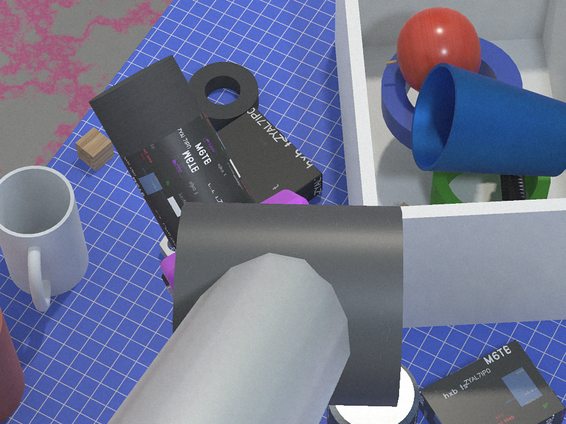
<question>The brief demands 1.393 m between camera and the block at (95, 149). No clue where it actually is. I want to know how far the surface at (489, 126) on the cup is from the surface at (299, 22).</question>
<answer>Straight line: 0.331 m.</answer>
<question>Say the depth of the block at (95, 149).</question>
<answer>Maybe 1.372 m.</answer>
